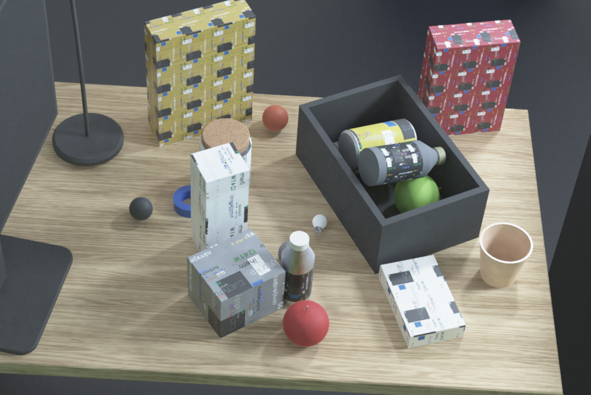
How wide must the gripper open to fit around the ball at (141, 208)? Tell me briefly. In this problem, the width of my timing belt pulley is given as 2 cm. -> Approximately 4 cm.
